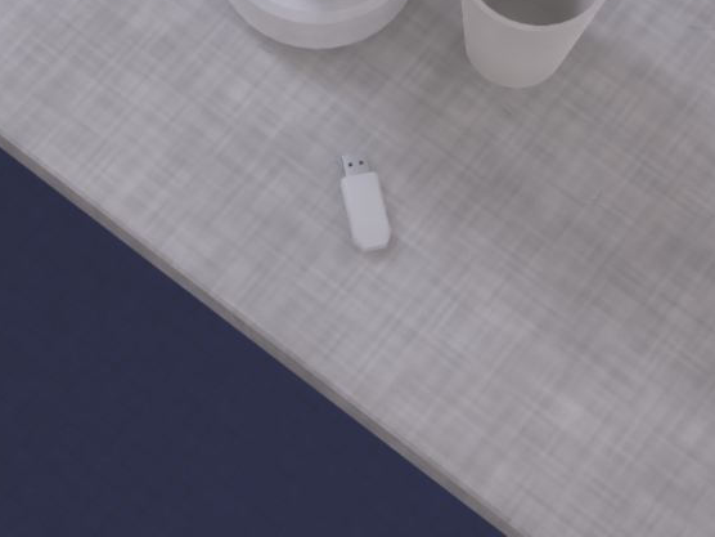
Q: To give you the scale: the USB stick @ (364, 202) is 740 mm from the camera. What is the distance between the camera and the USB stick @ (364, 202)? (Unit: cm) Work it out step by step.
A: Distance from the camera = 74.0 cm (as stated)
No estimate is needed, so the answer is 74.0 cm.
